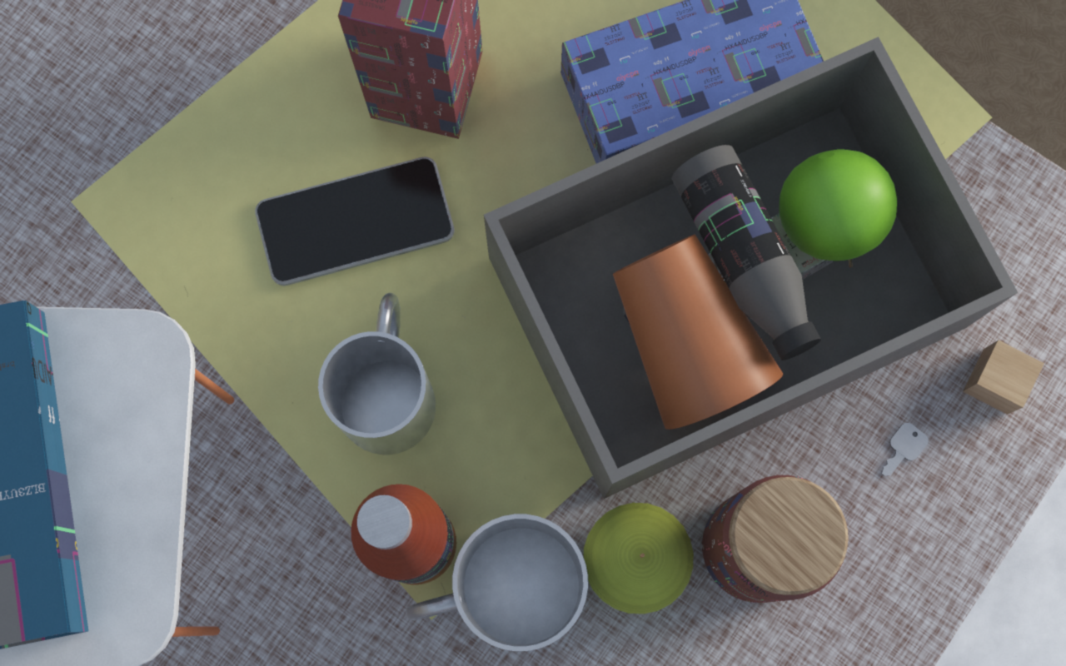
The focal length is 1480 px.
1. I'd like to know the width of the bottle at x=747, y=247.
Around 0.046 m across.
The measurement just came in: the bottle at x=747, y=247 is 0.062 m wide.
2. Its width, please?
0.062 m wide.
